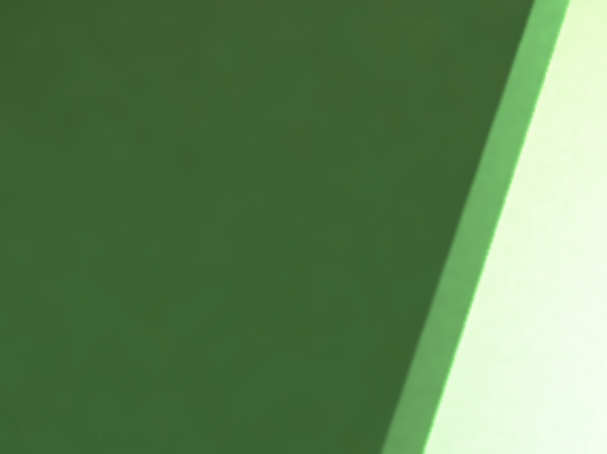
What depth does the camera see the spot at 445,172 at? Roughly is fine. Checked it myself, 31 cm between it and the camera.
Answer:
31 cm
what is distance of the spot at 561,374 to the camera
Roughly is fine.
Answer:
56 cm
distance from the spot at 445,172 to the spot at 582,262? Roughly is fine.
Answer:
28 cm
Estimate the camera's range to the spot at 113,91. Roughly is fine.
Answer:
32 cm
